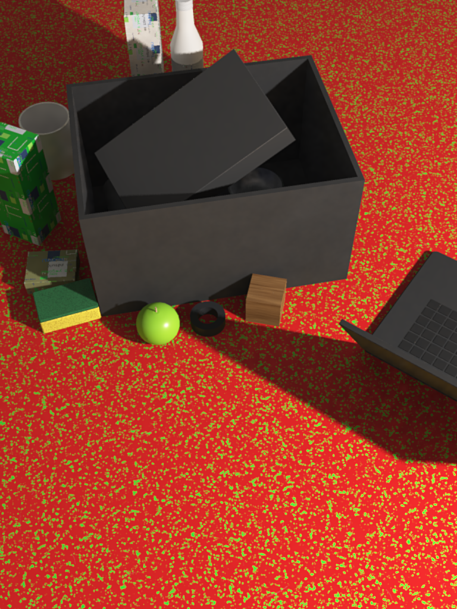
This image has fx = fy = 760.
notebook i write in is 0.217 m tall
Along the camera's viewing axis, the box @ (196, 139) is 1.099 m out.
